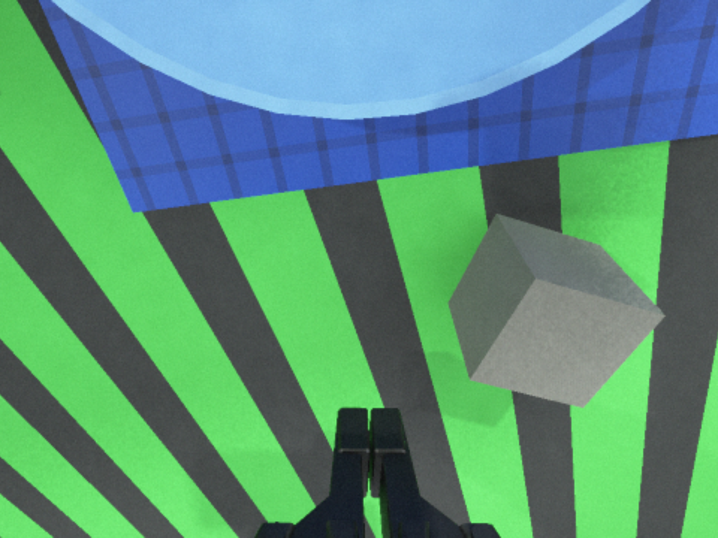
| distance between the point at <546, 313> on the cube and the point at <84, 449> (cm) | 23 |
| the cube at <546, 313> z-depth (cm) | 12 |
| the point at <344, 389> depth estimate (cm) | 20 |
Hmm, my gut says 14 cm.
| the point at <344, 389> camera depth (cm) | 20 |
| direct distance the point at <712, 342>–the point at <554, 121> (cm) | 12 |
